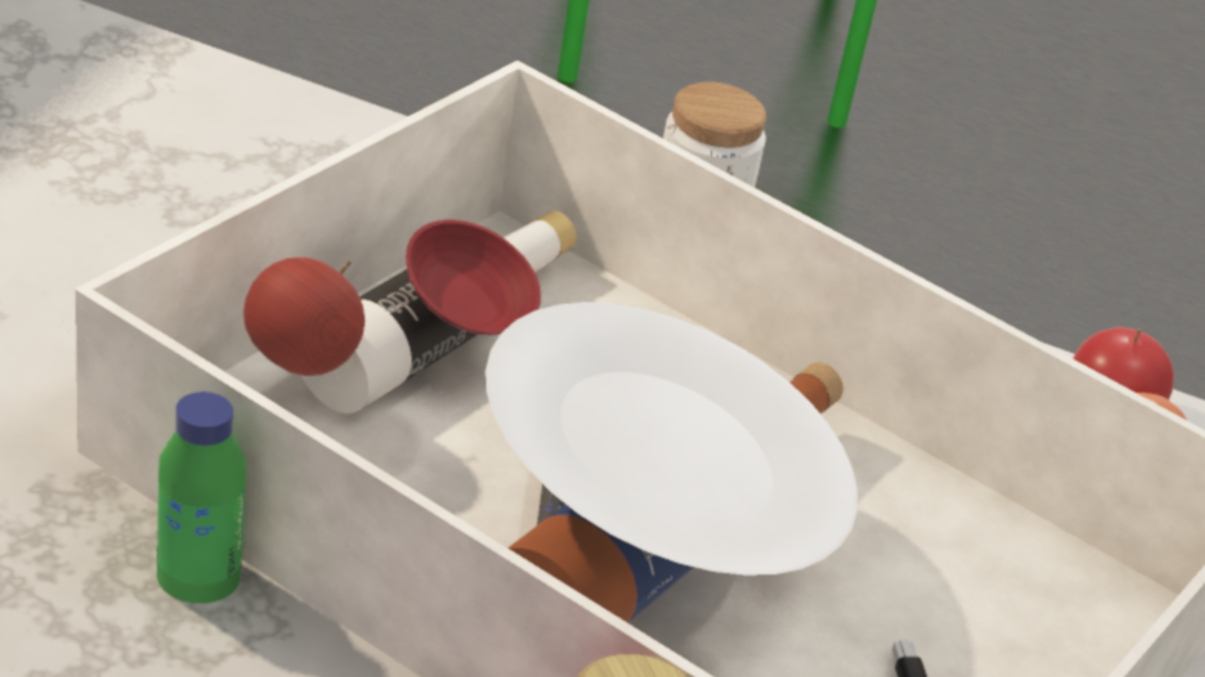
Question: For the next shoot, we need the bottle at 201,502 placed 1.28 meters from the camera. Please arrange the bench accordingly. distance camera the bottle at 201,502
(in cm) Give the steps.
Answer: Actual span ≈ 4.6 cm
Edge pixels: (159, 496), (245, 498)
Span in pixels = √((245 - 159)² + (498 - 496)²) = 86 px
Focal length ≈ 2260 px
Distance = focal length × actual span / span in pixels = 2260 × 4.6 / 86 = 120.9 cm
